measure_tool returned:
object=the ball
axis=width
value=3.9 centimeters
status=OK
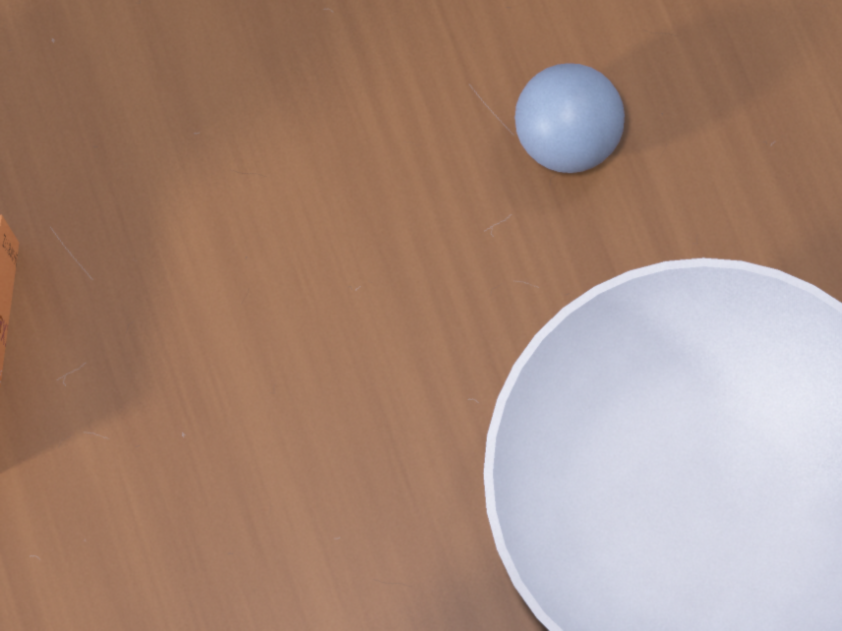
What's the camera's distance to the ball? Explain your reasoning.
True span: about 3.9 cm (from the question)
Endpoints: (531, 79), (607, 156)
Apparent span = sqrt((607 - 531)^2 + (156 - 79)^2) = 108 px
Focal length: about 2560 px
Depth = focal length * true span / apparent span = 2560 * 3.9 / 108 = 92.4 cm
